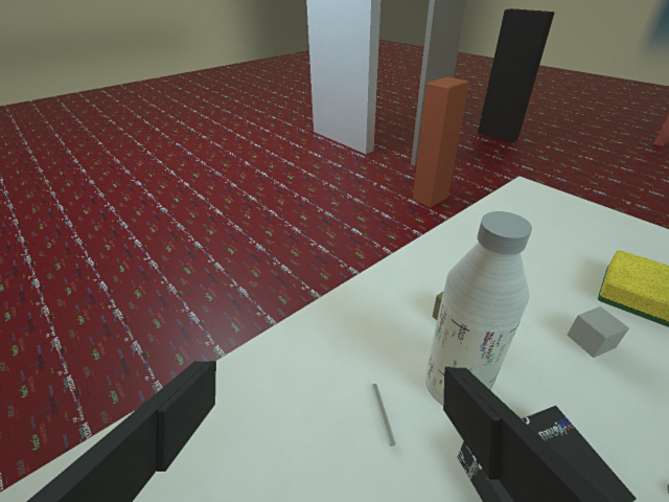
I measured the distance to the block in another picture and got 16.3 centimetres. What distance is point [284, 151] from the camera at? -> 246.8 centimetres
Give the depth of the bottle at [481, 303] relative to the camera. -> 24.9 centimetres
